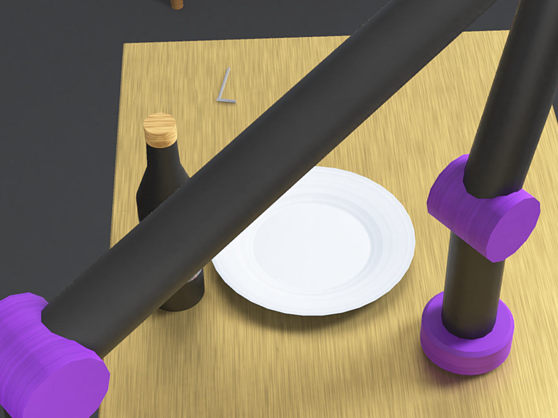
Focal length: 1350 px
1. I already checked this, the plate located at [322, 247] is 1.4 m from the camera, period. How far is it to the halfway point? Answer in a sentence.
It works out to 0.7 m.
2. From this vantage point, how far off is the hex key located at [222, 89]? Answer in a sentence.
The camera depth at the hex key located at [222, 89] is 1.58 m.
